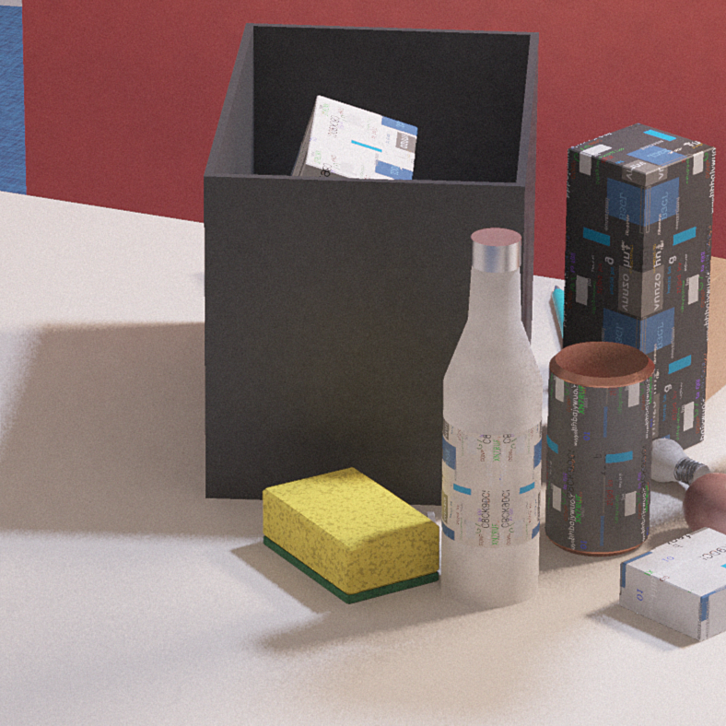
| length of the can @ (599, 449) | 0.4 ft. |
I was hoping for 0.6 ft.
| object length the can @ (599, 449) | 0.4 ft. |
